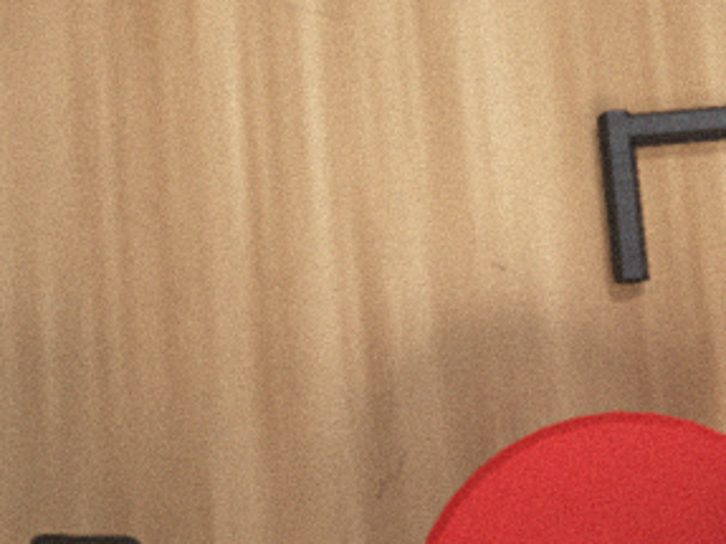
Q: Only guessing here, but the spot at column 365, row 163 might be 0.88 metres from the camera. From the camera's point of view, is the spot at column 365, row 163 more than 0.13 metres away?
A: Yes
